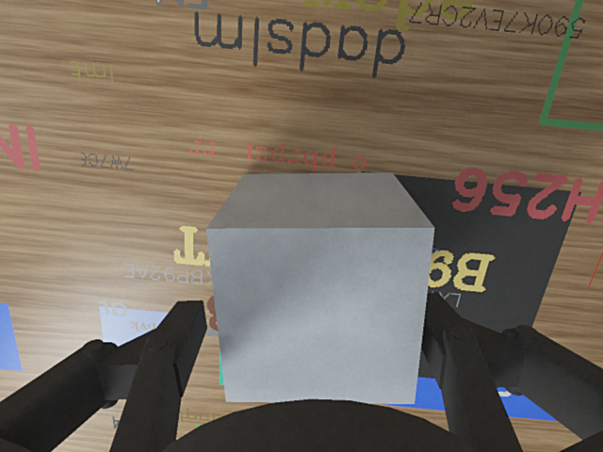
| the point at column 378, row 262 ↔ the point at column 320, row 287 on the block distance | 1.4 cm |
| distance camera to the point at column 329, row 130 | 12.2 cm |
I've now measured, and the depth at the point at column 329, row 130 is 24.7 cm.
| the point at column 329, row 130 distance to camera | 24.7 cm |
